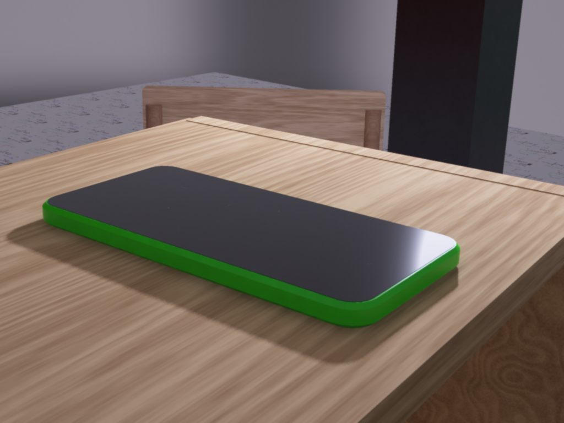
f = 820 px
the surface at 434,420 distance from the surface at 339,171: 14.4 centimetres.
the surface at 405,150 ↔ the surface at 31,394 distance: 337.1 centimetres.
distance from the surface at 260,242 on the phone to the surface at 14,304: 8.1 centimetres.
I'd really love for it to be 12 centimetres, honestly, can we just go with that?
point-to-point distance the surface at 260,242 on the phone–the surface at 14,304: 8.1 centimetres.
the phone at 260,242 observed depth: 27.7 centimetres.
